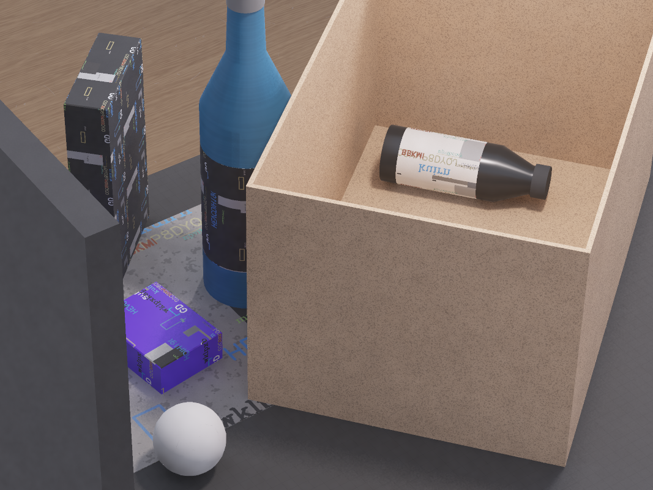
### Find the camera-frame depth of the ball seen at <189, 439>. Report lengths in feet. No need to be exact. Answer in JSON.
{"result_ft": 6}

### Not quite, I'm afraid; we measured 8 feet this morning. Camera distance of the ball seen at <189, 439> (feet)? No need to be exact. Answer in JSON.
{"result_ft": 8}

